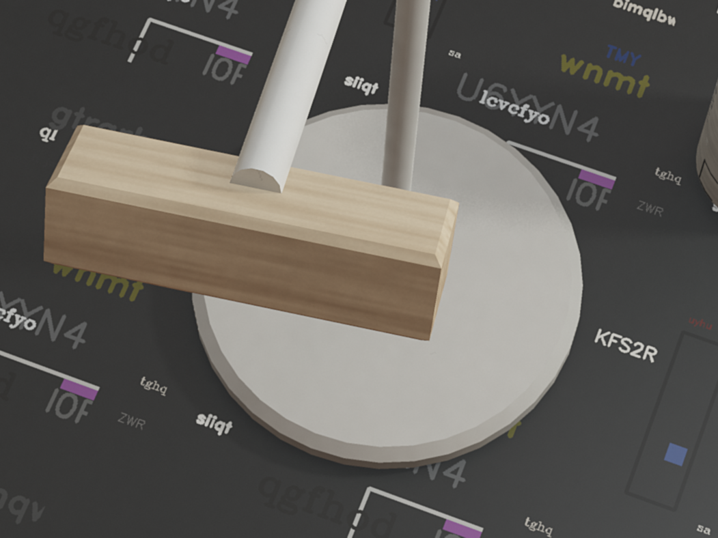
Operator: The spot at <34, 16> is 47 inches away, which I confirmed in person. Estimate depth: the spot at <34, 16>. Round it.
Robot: 47 inches
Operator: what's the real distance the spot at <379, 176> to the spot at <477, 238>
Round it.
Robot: About 2 inches
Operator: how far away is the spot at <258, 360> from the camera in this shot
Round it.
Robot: About 43 inches
